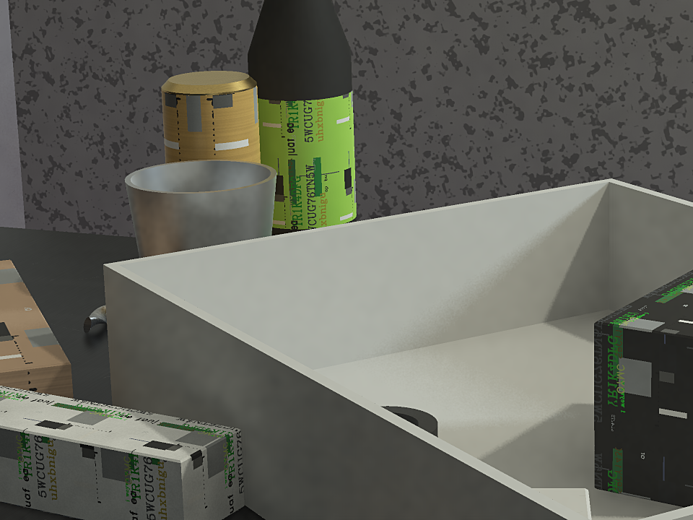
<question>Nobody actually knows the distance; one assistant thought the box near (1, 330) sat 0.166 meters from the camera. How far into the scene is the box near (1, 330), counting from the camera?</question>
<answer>1.006 meters</answer>
